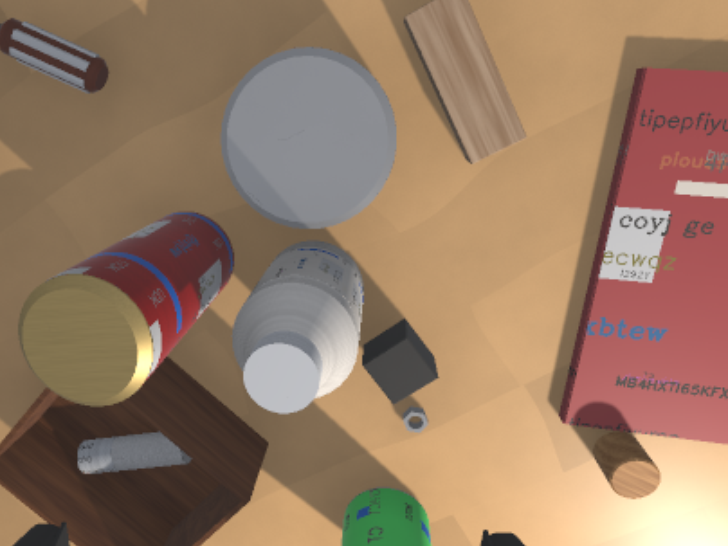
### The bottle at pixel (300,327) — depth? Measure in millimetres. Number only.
238

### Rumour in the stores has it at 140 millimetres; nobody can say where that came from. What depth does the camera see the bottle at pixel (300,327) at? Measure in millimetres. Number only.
238

